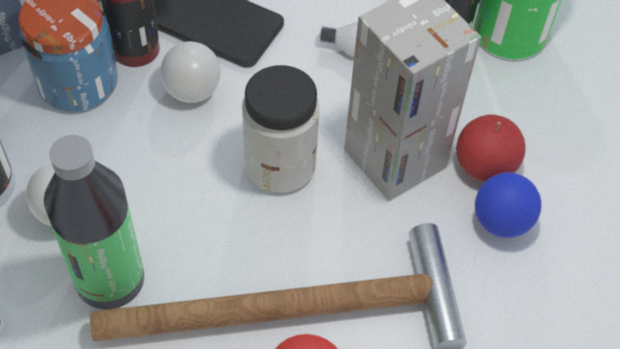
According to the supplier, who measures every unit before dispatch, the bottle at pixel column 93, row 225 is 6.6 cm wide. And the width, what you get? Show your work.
True size = 6.6 cm, as given
So the width is 6.6 cm.
